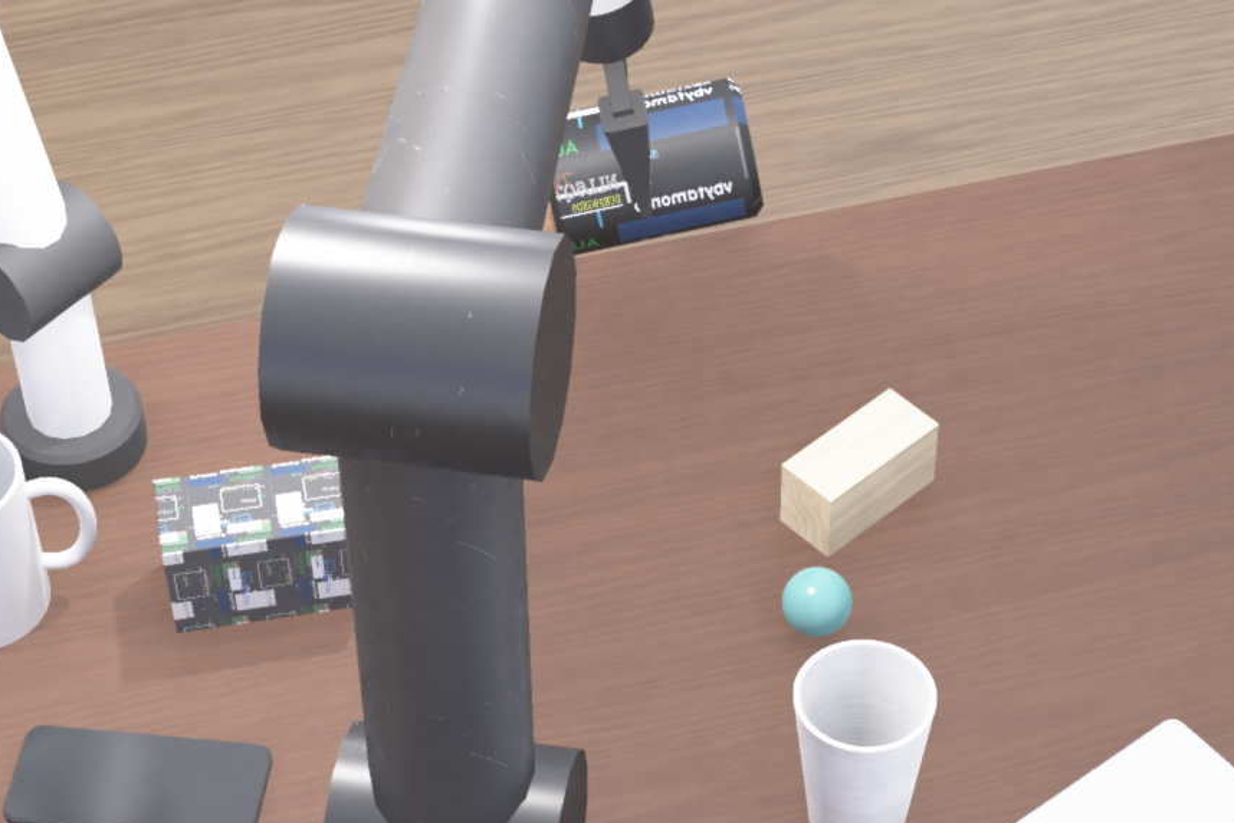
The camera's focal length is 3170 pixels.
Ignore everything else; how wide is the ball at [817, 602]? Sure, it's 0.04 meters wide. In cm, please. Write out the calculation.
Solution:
Physical span = 4.0 cm (as stated)
There's nothing to calculate: the width is 4.0 cm.
